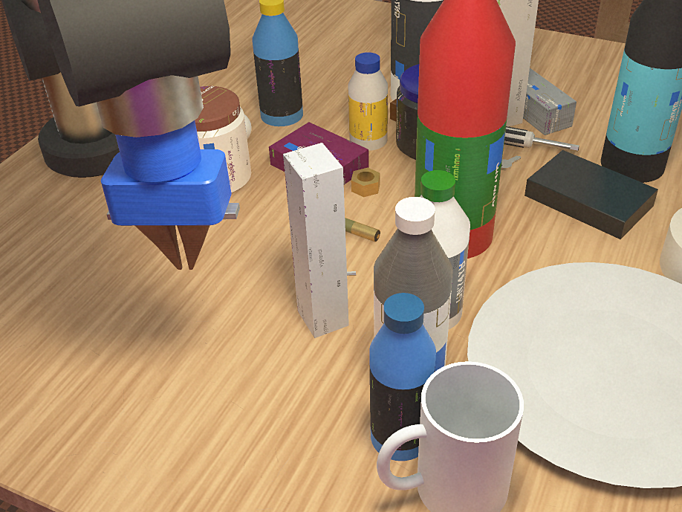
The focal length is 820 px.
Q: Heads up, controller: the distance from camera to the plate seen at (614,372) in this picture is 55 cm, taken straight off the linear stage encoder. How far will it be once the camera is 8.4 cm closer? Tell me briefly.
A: Going by the figure you gave, it's 46.6 cm.
